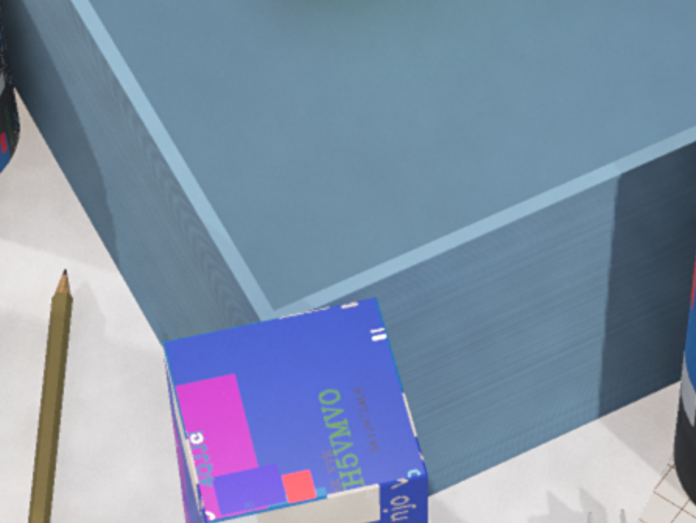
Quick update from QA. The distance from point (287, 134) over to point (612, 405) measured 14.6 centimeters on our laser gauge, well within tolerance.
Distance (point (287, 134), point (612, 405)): 14.6 centimeters
